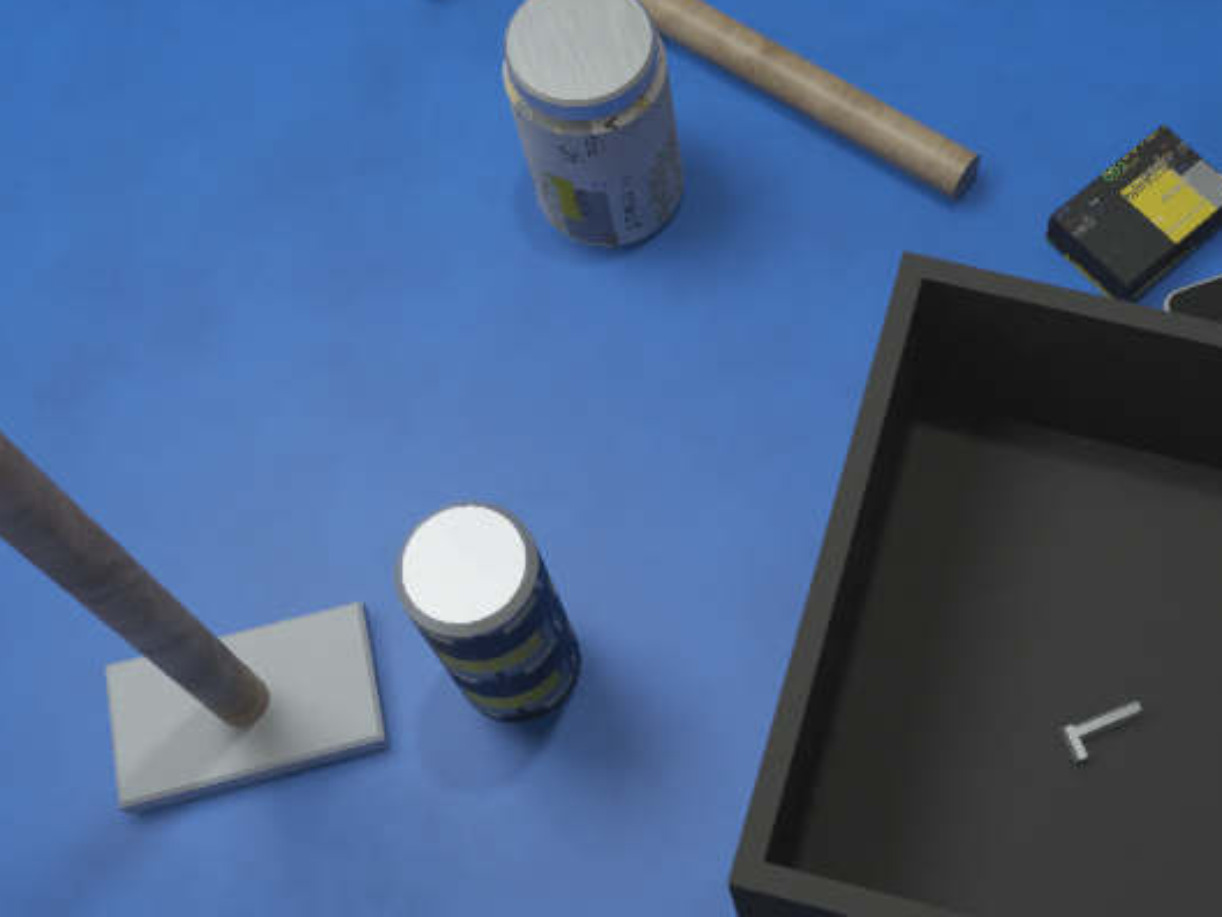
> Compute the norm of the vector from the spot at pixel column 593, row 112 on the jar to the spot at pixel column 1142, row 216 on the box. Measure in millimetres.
Around 265 millimetres.
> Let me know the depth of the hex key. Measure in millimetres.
Around 772 millimetres.
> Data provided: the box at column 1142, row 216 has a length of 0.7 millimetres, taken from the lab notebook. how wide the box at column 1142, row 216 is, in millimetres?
Around 54 millimetres.
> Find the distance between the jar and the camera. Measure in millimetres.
Around 774 millimetres.
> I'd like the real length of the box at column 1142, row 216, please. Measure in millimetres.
I think there's been a mix-up: it looks like 82 millimetres, not 0.7 millimetres.
